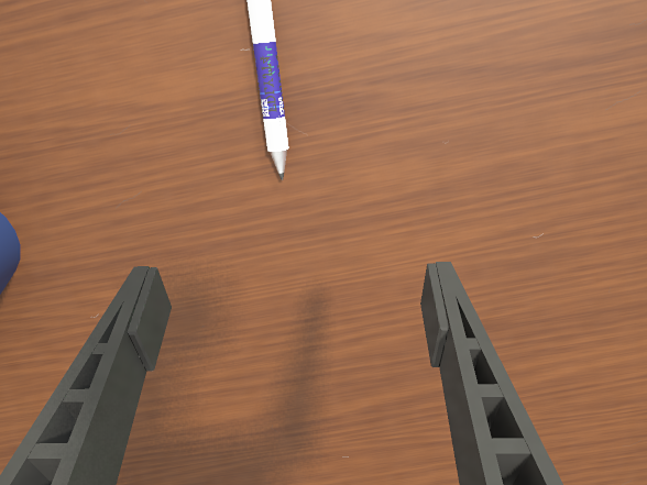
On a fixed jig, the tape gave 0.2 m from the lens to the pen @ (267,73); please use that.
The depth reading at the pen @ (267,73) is 0.2 m.
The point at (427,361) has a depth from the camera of 0.257 m.
